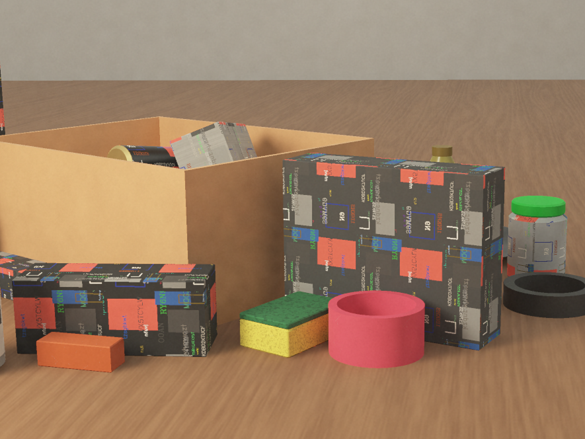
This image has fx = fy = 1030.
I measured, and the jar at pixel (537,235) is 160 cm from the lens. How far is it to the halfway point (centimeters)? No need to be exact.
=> 80
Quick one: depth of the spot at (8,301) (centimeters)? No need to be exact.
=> 159
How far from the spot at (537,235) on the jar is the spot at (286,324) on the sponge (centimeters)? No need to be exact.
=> 50
